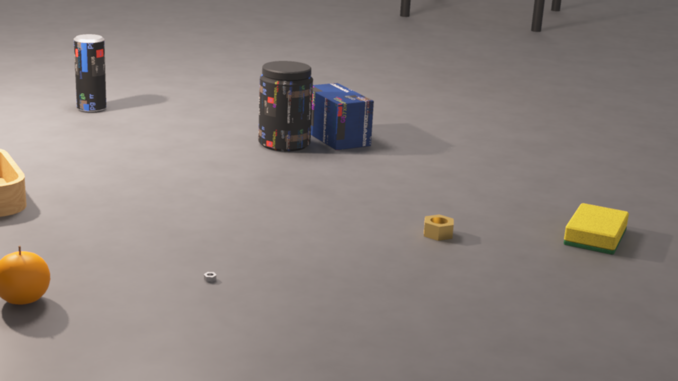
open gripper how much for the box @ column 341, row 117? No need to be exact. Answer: I'd put it at 11 cm.
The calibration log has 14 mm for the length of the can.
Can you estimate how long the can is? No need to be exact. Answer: 14 mm can't be right. It looks like about 14 cm.
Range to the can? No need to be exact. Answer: I'd say 176 cm.
